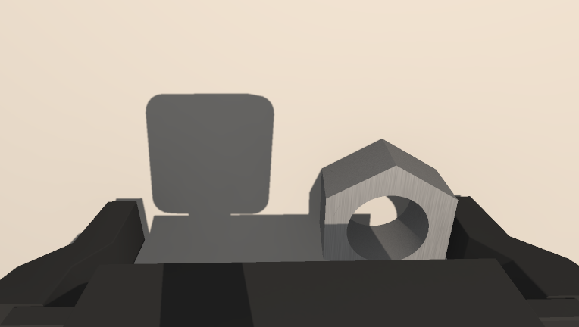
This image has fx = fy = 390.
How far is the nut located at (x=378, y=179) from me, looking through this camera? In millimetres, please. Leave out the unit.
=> 113
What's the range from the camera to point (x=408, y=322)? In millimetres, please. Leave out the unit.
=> 63
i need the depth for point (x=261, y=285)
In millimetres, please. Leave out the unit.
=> 70
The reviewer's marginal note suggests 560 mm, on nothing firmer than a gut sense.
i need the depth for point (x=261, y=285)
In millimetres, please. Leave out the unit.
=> 70
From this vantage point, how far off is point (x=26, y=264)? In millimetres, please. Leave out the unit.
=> 101
